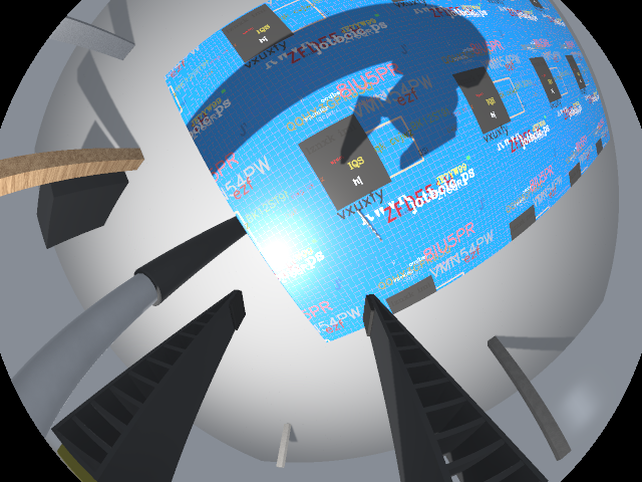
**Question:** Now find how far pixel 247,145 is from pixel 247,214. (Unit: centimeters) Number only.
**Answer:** 10

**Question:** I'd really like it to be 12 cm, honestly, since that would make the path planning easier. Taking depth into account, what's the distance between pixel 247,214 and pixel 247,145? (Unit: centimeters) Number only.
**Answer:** 10

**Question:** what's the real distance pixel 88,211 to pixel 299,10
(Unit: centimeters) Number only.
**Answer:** 196.8

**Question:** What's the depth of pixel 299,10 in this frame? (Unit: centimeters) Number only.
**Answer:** 18.7

